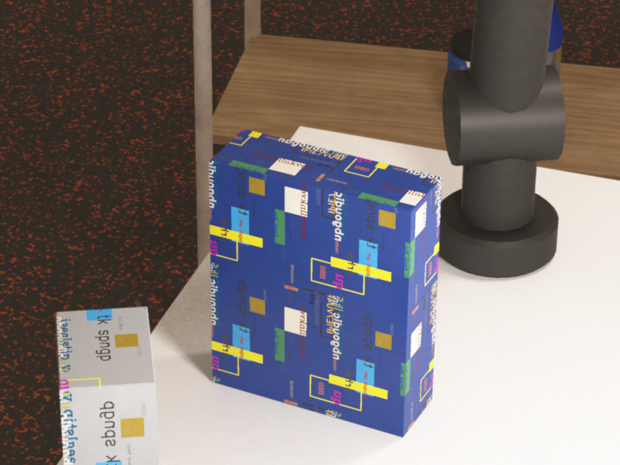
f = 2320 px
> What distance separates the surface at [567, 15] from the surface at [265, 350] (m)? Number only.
2.09
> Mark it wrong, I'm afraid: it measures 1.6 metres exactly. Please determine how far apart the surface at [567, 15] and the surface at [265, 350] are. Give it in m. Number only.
1.6
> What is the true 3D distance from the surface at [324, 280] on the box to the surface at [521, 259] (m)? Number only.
0.21
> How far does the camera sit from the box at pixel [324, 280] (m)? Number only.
1.3
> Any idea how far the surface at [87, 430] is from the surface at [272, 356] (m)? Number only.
0.19
